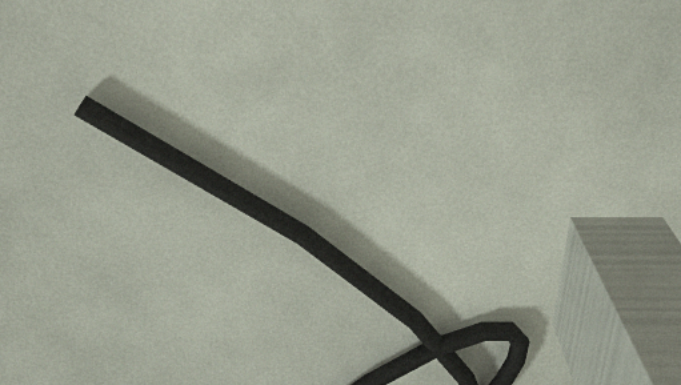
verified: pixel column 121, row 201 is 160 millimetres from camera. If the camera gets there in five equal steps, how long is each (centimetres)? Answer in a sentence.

That would be 3.2 cm.

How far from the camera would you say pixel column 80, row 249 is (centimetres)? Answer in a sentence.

The depth is 16.6 cm.

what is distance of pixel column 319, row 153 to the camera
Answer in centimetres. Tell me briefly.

15.5 cm from the camera.

